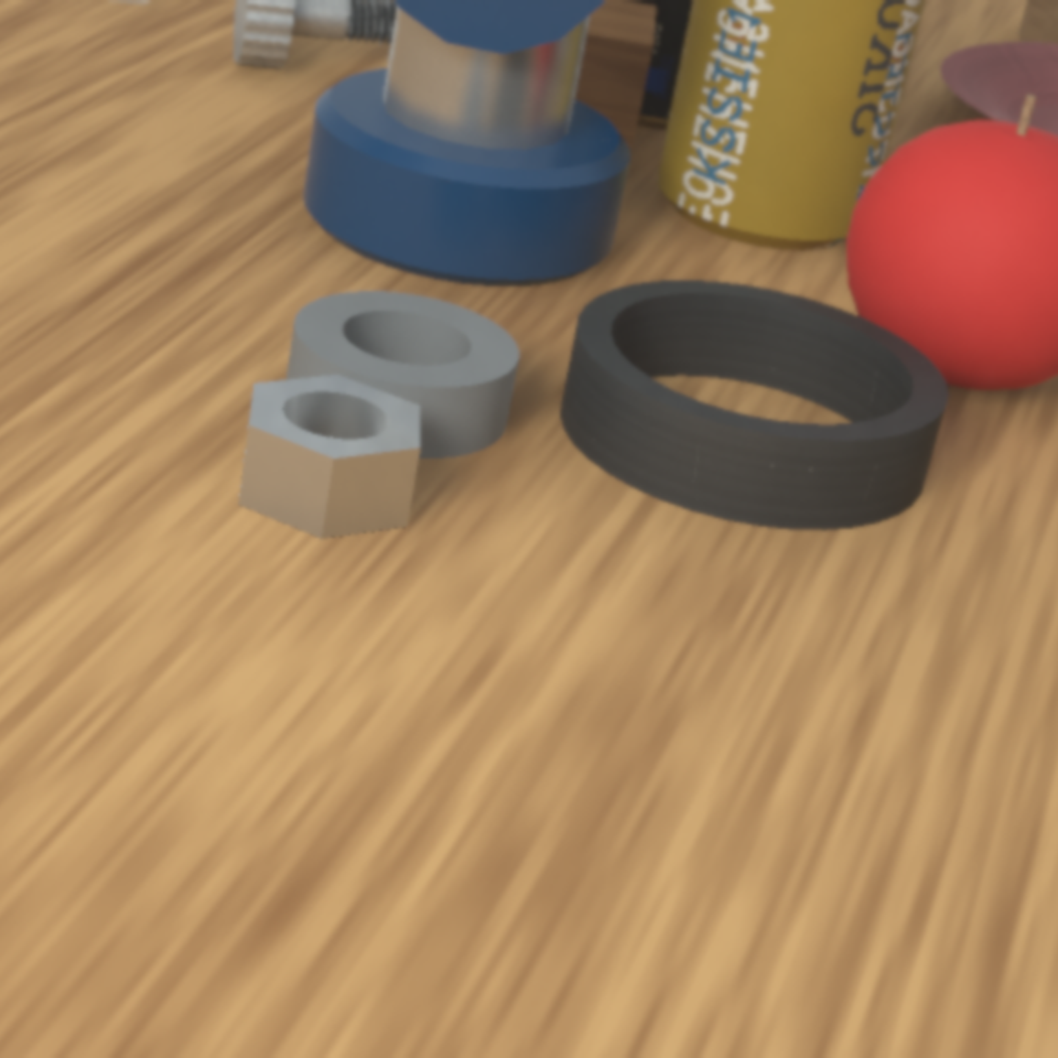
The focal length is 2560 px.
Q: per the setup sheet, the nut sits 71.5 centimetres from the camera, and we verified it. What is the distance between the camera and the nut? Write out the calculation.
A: Depth = 71.5 cm (from the question)
No estimate is needed, so the answer is 71.5 cm.
